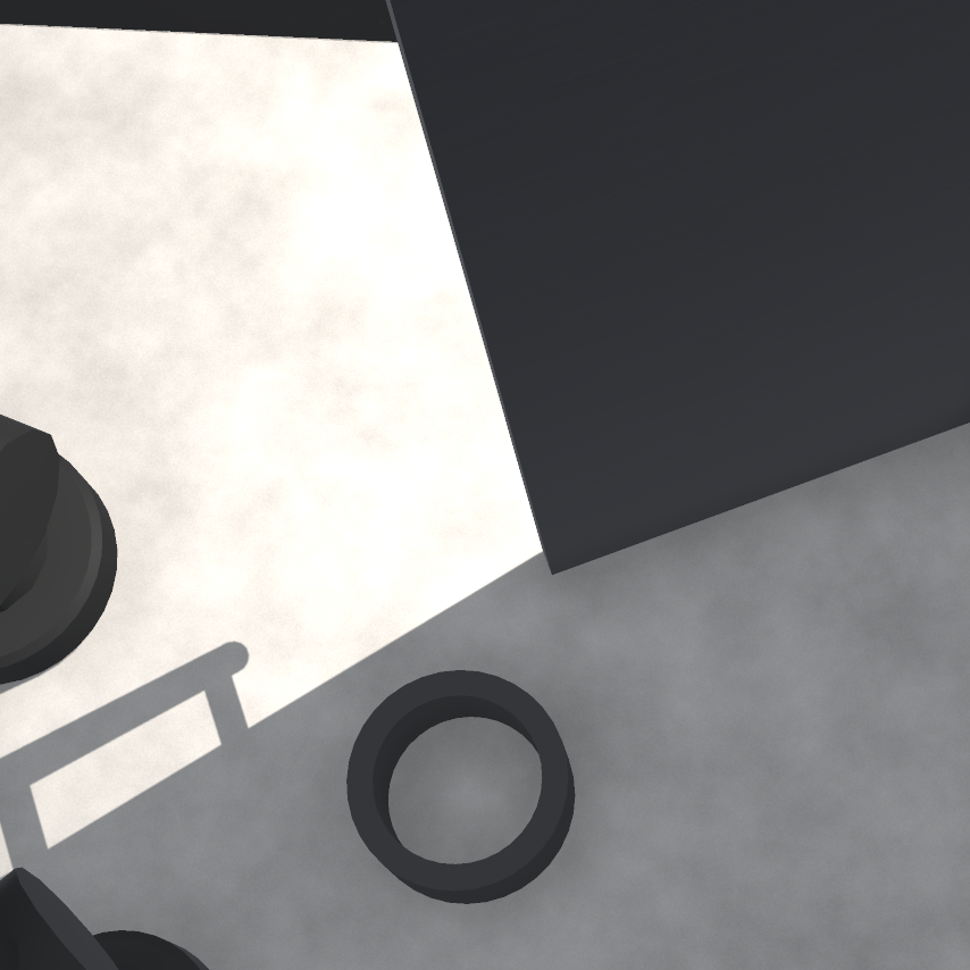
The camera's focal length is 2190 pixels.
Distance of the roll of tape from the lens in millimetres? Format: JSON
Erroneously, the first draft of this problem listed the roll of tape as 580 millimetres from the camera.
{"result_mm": 1006}
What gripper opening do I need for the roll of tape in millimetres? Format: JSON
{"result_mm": 105}
